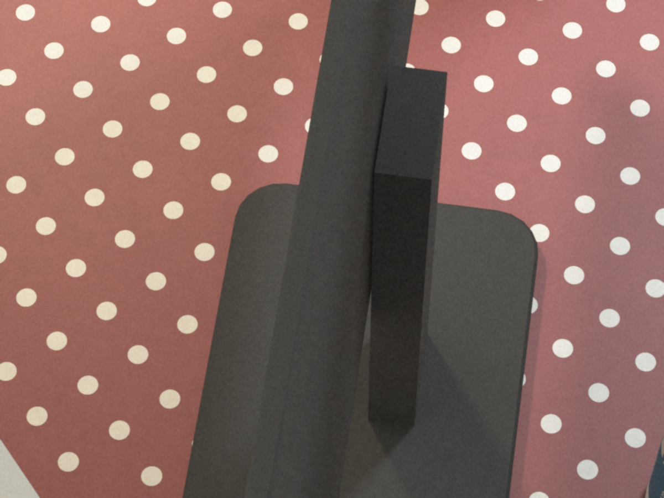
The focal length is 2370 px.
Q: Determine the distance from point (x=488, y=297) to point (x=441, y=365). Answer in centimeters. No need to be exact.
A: 5
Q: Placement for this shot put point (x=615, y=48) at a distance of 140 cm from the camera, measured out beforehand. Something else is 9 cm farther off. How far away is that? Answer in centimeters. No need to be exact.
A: 149
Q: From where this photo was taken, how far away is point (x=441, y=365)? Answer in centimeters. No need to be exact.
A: 129
